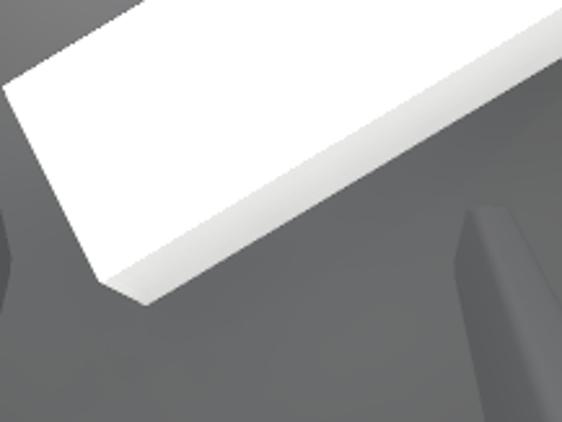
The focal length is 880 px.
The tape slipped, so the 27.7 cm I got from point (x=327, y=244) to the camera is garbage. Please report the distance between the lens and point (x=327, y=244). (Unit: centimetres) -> ~21.9 cm.
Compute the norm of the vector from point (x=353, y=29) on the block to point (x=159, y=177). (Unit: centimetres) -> ~5.3 cm.
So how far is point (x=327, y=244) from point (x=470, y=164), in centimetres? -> ~4 cm.
